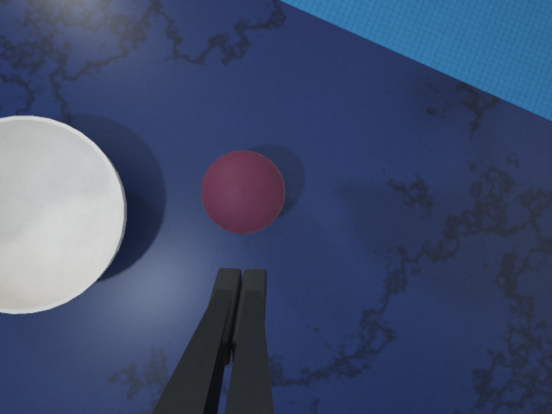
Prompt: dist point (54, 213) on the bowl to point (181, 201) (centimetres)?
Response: about 10.9 cm

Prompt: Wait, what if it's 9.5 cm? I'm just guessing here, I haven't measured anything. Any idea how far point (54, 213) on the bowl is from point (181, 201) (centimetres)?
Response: about 10.9 cm

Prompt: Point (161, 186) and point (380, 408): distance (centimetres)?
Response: about 28.5 cm

